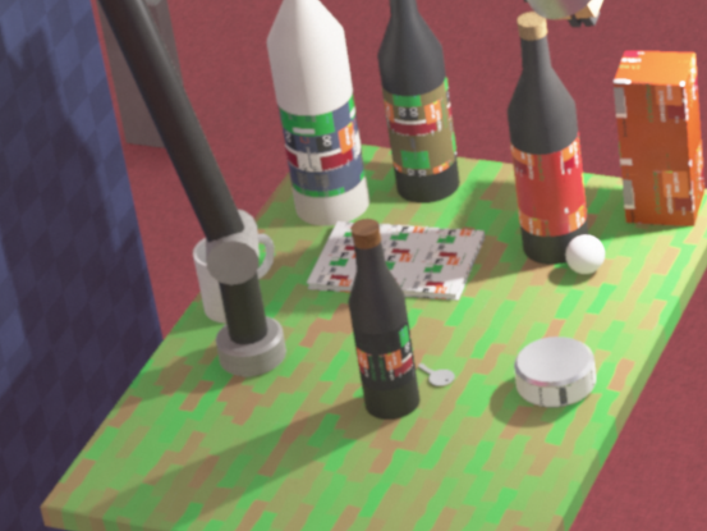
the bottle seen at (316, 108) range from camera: 10.4ft.
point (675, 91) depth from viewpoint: 10.1ft.
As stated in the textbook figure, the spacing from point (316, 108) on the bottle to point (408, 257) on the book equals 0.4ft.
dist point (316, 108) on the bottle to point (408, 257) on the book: 0.4ft.
